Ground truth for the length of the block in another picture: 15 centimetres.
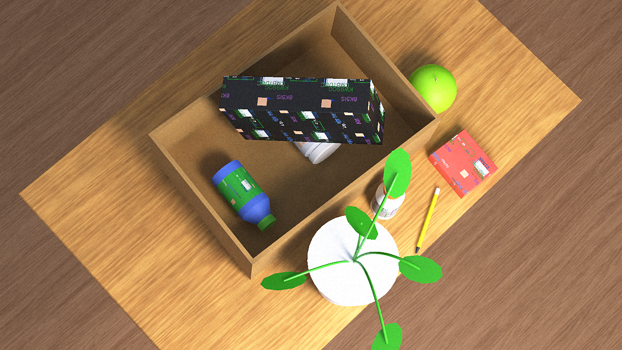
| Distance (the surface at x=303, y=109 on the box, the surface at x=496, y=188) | 131 centimetres |
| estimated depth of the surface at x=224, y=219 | 172 centimetres |
